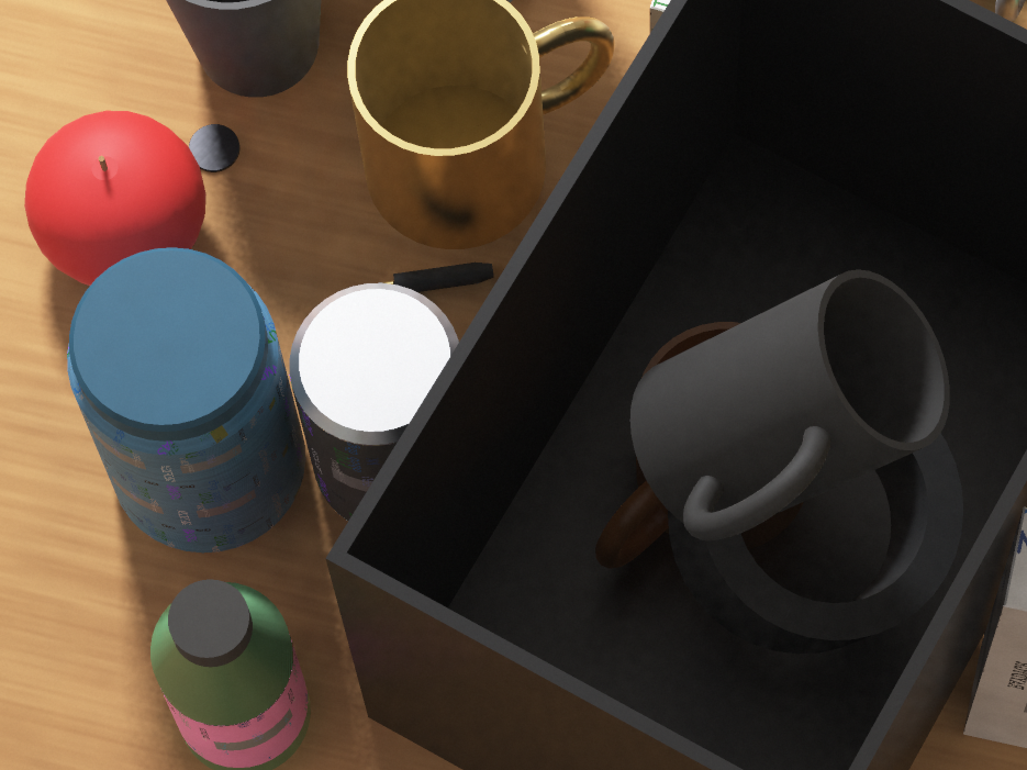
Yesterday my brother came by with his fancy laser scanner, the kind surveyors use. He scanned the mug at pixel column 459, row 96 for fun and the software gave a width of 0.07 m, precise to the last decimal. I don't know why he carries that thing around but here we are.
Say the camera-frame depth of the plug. Along the camera's viewing axis, the plug is 1.2 m out.
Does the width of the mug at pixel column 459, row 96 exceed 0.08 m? no
